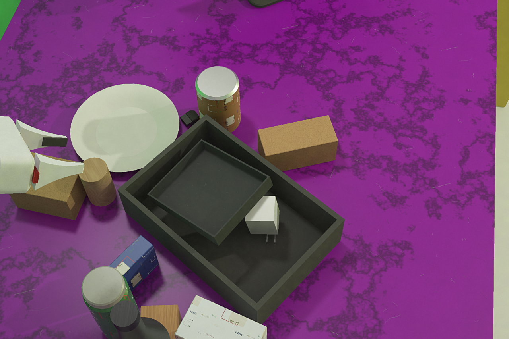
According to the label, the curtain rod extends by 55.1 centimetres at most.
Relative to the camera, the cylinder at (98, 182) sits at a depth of 110.5 centimetres.
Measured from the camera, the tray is 110.5 centimetres away.
